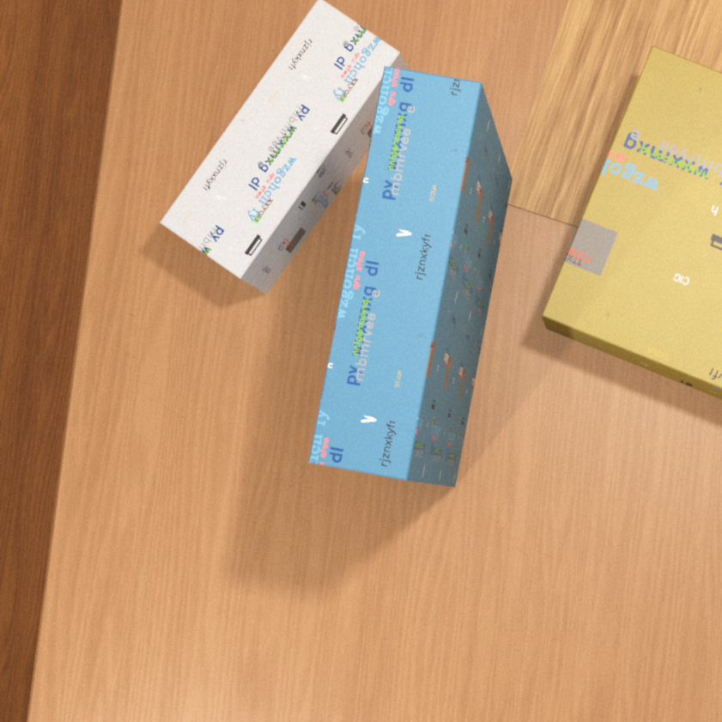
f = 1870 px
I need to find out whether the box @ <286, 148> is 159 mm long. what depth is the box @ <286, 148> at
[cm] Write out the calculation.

Actual size: about 17.3 cm
Opposite edges: (212, 258), (371, 33)
Apparent size = sqrt((371 - 212)^2 + (258 - 33)^2) = 276 px
Depth = focal length * actual size / apparent size = 1870 * 17.3 / 276 = 117.2 cm
